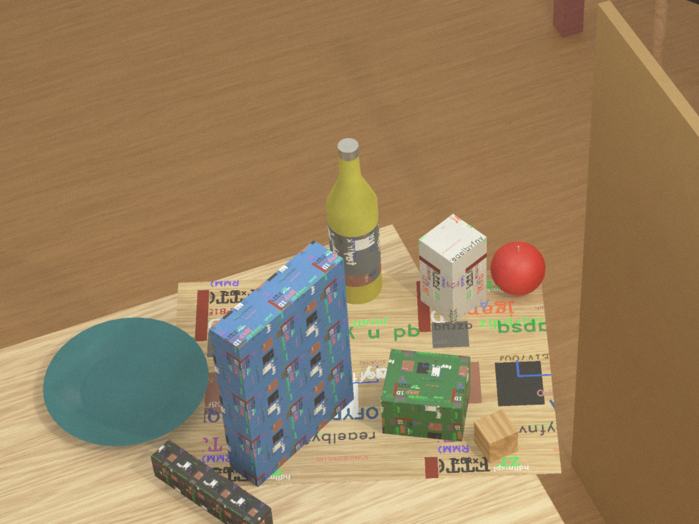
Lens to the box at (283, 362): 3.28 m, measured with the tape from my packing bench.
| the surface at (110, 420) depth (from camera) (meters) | 3.53 |
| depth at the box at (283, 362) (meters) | 3.28 |
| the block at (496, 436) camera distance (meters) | 3.4 |
